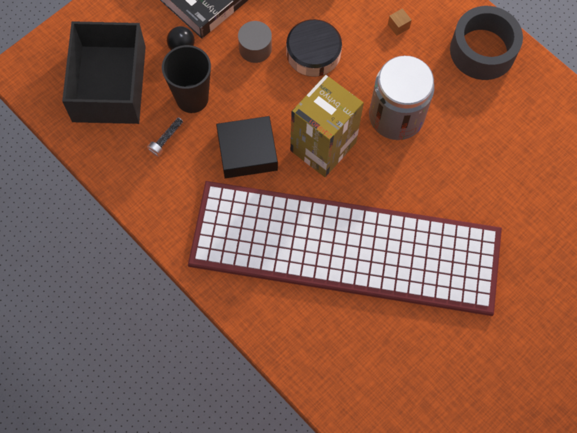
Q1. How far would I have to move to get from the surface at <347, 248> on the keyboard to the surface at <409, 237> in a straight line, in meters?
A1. 0.09

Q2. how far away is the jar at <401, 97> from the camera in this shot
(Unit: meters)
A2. 1.29

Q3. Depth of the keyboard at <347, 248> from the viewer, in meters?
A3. 1.32

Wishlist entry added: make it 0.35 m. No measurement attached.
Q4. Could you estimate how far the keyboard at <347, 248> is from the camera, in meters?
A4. 1.32

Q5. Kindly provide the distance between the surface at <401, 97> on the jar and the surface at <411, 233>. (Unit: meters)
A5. 0.19

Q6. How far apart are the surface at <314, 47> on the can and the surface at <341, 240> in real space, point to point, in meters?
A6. 0.3

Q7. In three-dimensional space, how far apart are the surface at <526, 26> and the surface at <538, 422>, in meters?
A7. 1.39

